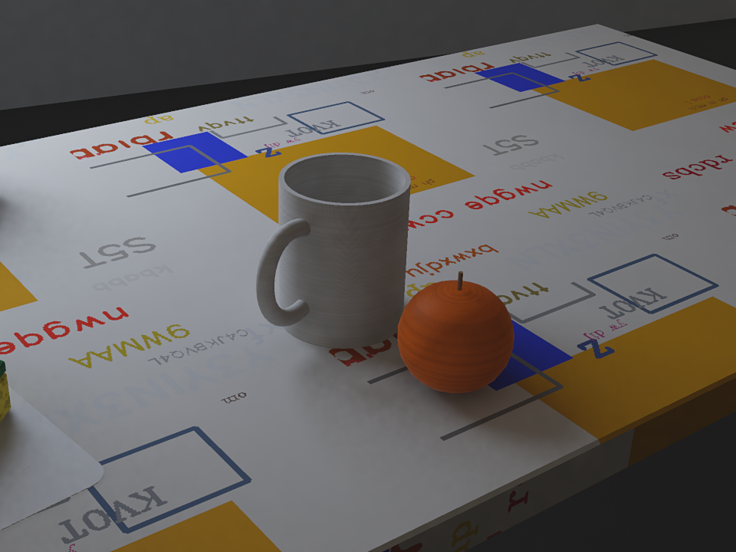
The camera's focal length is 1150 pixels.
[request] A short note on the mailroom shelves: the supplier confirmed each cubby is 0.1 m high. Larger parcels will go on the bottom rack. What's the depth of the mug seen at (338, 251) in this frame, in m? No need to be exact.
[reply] 0.62
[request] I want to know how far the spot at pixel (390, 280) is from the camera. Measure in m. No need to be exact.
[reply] 0.65
